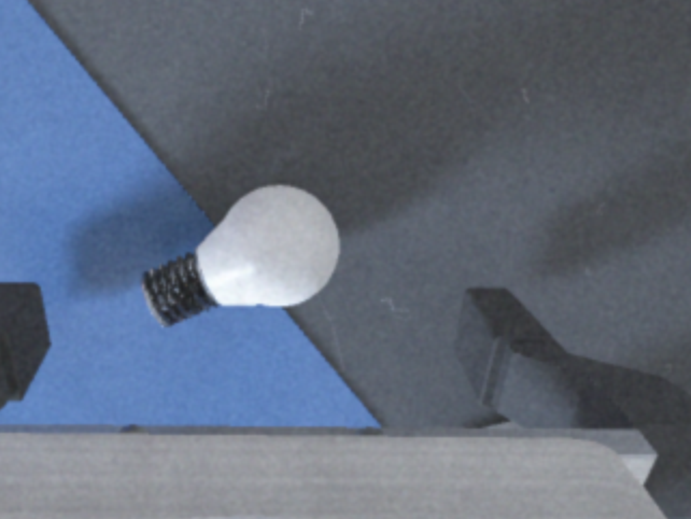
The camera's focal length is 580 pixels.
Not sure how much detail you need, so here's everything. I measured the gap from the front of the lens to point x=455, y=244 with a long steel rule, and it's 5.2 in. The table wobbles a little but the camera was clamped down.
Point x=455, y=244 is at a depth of 5.2 in.
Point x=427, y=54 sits 4.5 in from the camera.
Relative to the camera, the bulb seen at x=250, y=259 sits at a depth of 4 in.
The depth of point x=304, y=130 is 4.5 in.
